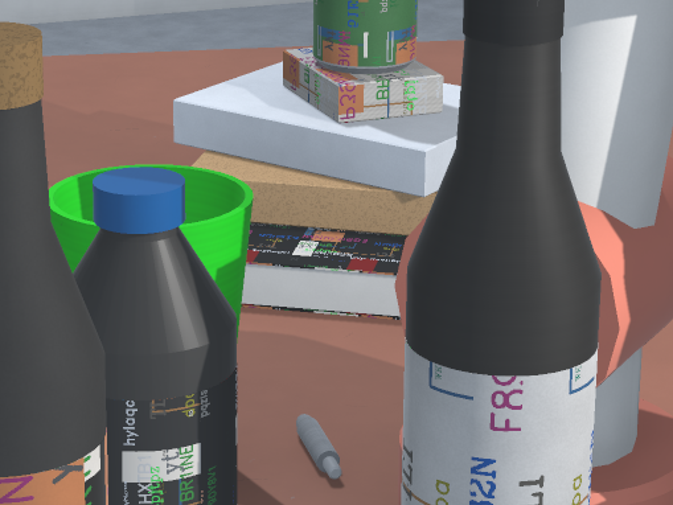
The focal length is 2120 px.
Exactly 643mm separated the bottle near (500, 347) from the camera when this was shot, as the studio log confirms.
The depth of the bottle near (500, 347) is 643mm.
